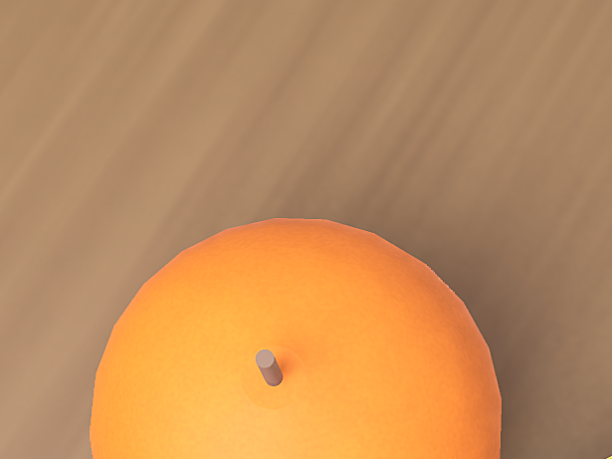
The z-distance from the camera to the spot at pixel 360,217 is 30 centimetres.
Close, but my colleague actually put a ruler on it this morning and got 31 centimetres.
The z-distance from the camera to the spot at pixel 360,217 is 31 centimetres.
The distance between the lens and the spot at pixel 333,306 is 25 centimetres.
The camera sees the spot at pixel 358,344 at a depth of 24 centimetres.
